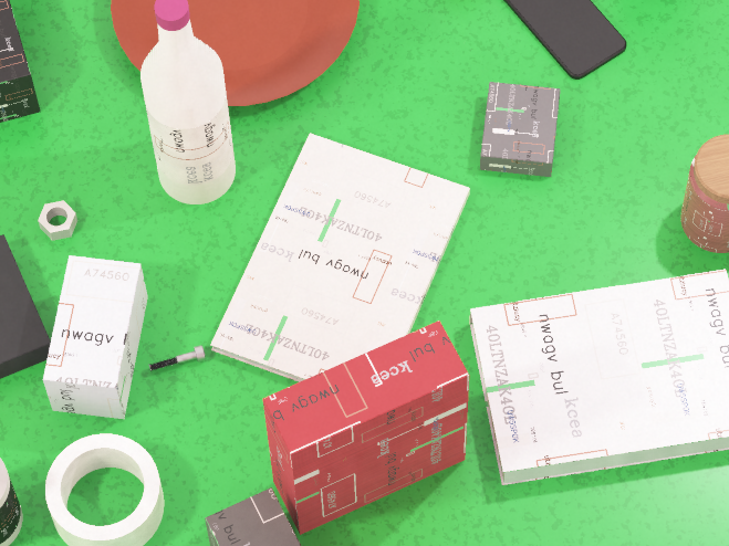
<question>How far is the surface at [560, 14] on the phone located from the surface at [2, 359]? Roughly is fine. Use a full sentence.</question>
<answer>Taking depth into account, the surface at [560, 14] on the phone and the surface at [2, 359] are 0.7 metres apart.</answer>
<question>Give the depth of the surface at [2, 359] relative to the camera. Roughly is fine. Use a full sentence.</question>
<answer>The camera is separated from the surface at [2, 359] by 2.4 metres.</answer>
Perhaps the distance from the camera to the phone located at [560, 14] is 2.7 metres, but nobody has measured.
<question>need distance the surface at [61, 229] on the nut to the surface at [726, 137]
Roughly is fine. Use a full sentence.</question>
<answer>Between the surface at [61, 229] on the nut and the surface at [726, 137], the distance is 0.6 metres.</answer>
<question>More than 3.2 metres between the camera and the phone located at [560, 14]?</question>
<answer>no</answer>
